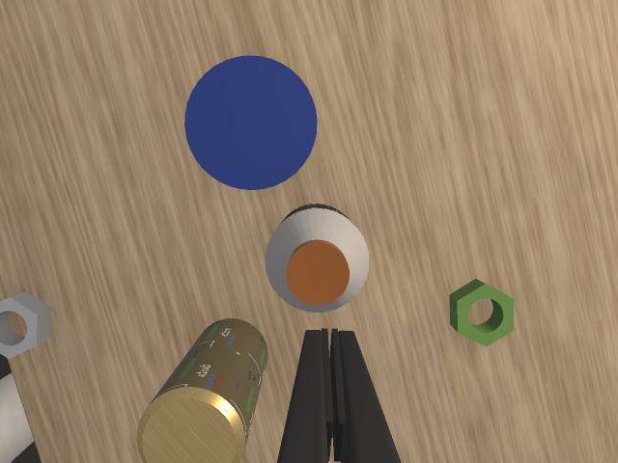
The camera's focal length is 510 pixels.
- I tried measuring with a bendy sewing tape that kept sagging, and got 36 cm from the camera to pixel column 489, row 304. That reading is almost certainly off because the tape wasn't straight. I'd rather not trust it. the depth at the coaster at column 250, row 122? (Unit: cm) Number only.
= 35.9
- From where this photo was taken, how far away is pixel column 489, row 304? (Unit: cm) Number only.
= 37.4
